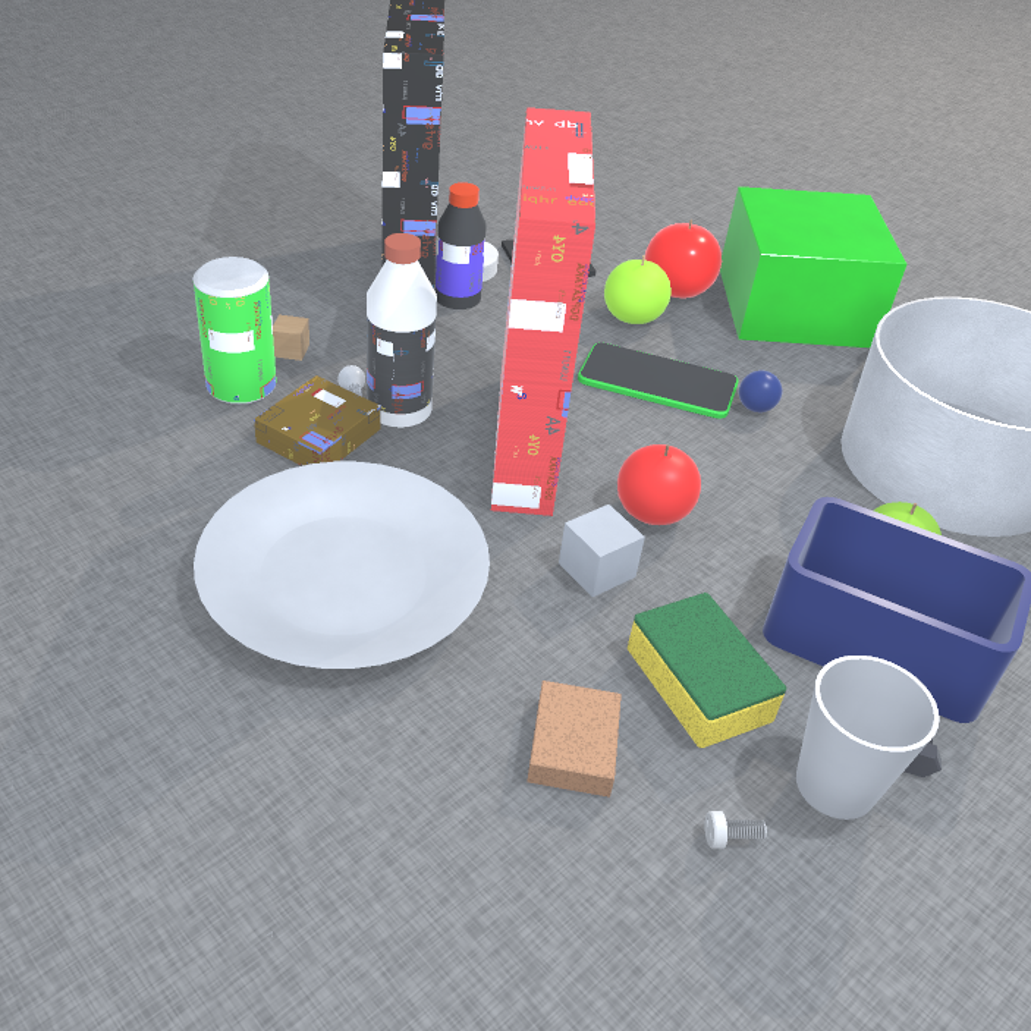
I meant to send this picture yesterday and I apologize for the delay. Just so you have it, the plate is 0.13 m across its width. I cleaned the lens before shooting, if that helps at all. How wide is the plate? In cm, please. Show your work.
Actual span ~ 13.0 cm (given)
There's nothing to calculate: the width is 13.0 cm.
